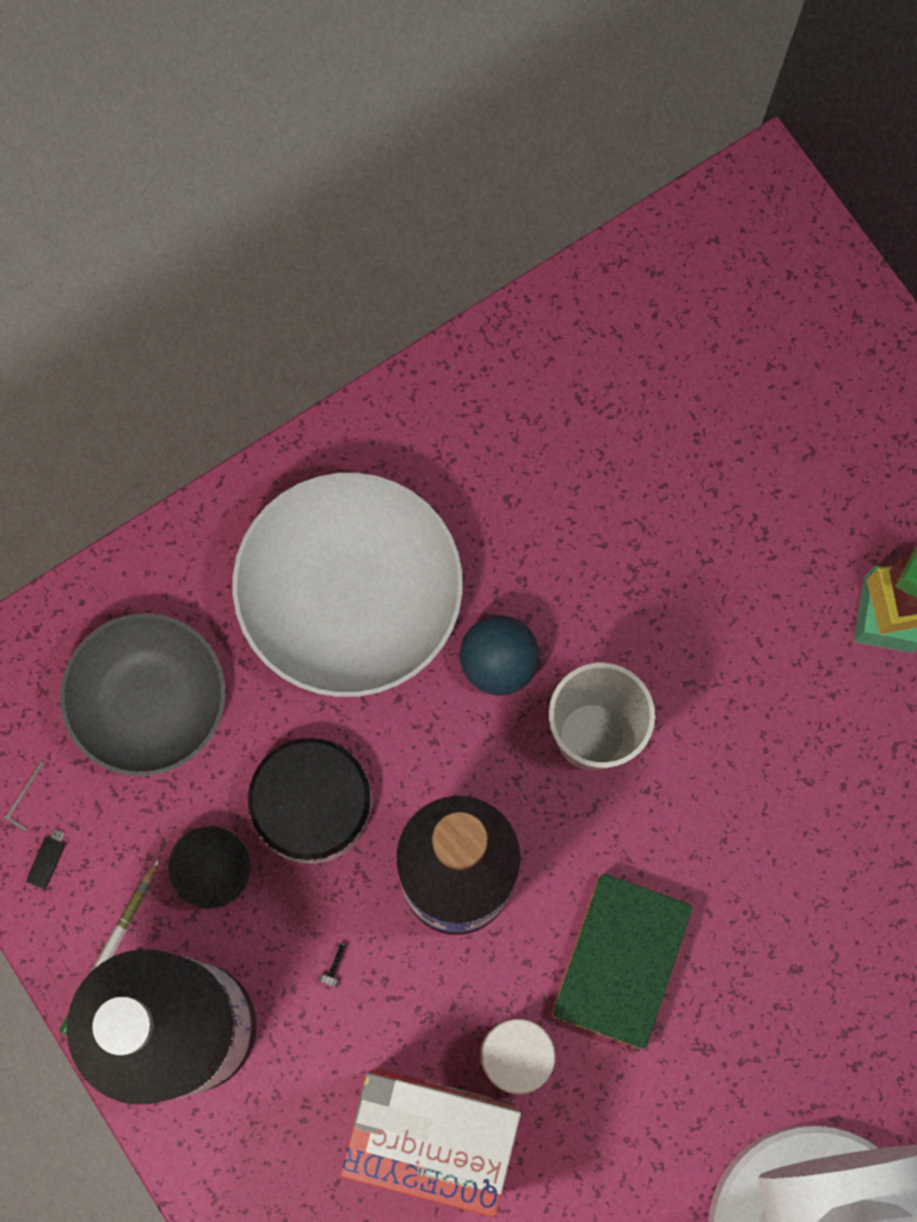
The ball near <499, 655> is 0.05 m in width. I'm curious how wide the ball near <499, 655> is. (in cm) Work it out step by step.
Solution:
Physical span = 5.0 cm (your figure)
No estimate is needed, so the answer is 5.0 cm.
